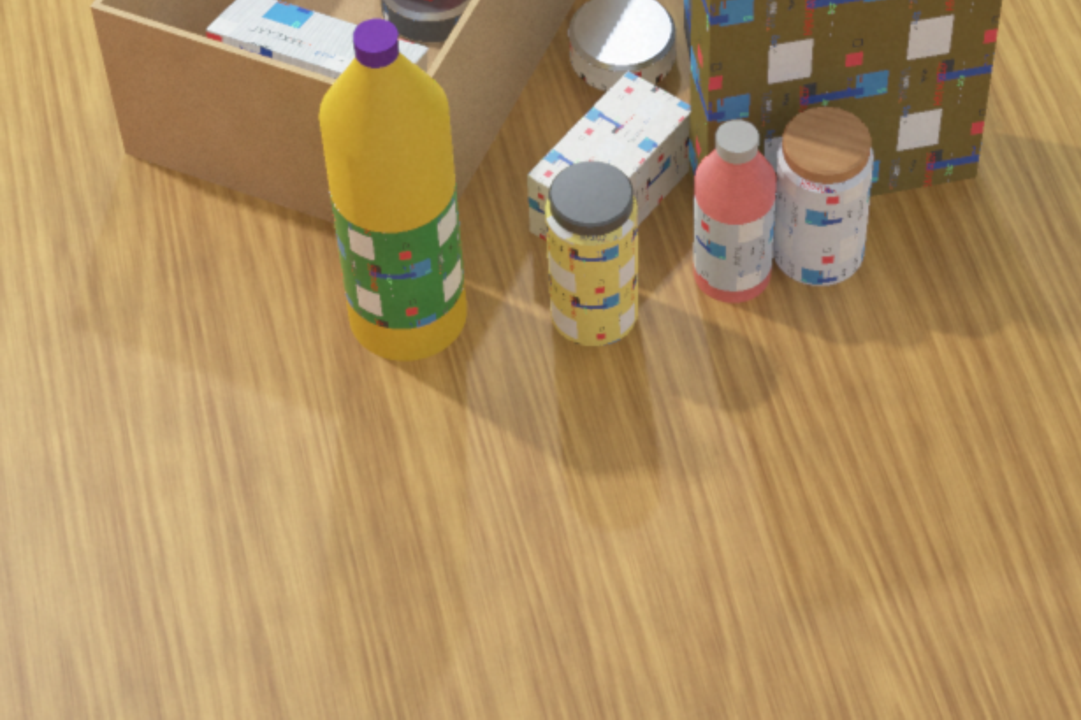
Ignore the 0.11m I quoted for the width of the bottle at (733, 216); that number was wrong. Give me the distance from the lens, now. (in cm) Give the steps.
Physical span ≈ 5.7 cm
Opposite edges: (695, 211), (774, 211)
Span in the image = 774 - 695 = 79 px
Focal length ≈ 2750 px
Distance = focal length * physical span / span in the image = 2750 * 5.7 / 79 = 198.4 cm
